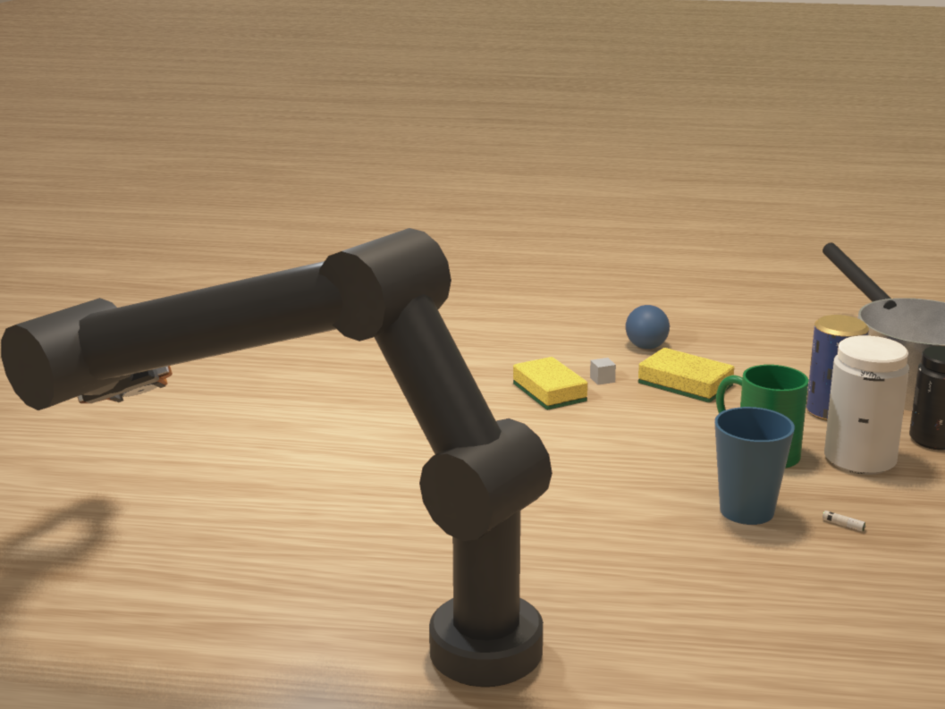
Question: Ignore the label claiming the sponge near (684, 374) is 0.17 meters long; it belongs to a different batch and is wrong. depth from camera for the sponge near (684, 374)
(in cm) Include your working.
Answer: Real size ≈ 11.0 cm
Opposite edges: (641, 362), (719, 383)
Size in the image = √((719 - 641)² + (383 - 362)²) = 81 px
Focal length ≈ 1230 px
Distance from the camera = focal length × real size / size in the image = 1230 × 11.0 / 81 = 167.0 cm
